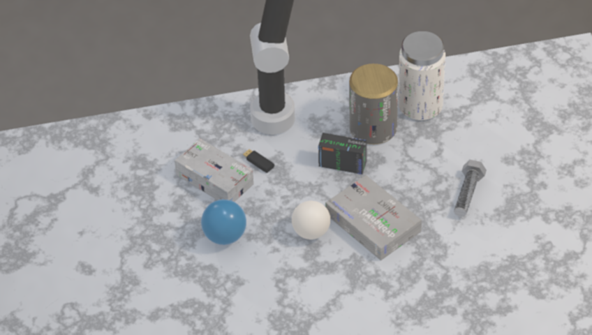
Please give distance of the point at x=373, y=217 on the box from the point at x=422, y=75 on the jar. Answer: 0.24 m
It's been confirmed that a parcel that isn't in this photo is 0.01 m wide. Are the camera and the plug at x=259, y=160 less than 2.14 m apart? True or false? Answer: false
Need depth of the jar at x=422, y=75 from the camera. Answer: 2.73 m
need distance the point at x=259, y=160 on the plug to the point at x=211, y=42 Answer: 1.44 m
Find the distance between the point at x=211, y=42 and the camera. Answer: 4.15 m
